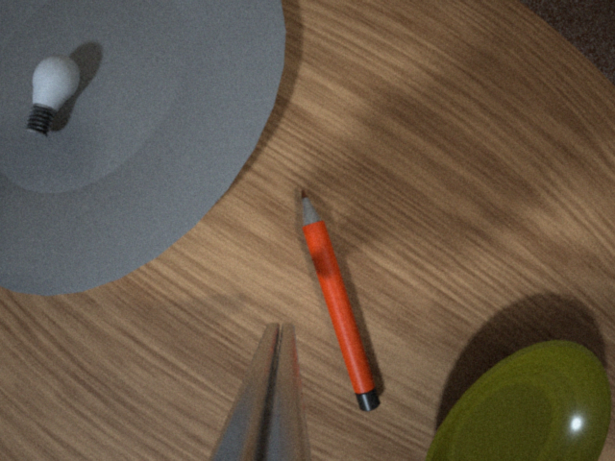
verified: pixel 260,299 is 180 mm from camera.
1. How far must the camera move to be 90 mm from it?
90 mm
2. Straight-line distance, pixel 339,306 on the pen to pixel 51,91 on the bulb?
182 mm
